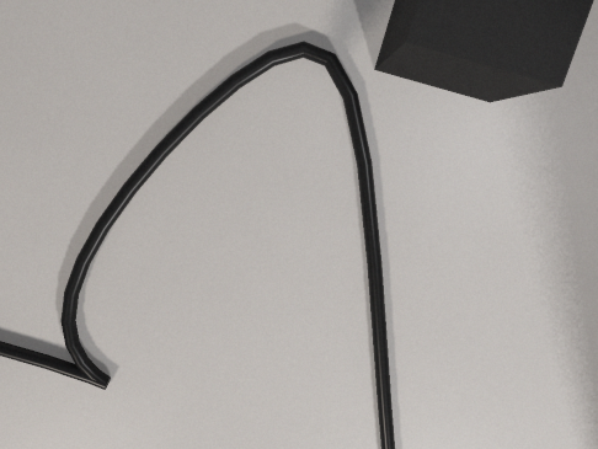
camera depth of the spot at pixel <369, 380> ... 172mm
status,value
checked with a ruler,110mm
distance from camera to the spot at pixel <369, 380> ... 110mm
